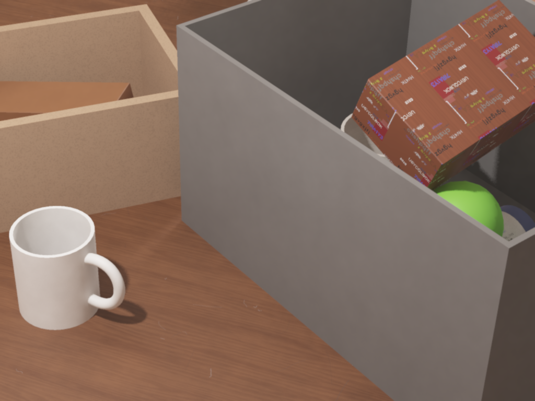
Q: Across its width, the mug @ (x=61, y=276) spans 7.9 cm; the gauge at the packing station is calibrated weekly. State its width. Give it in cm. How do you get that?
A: Physical size ≈ 7.9 cm, as given
Answer: 7.9 cm
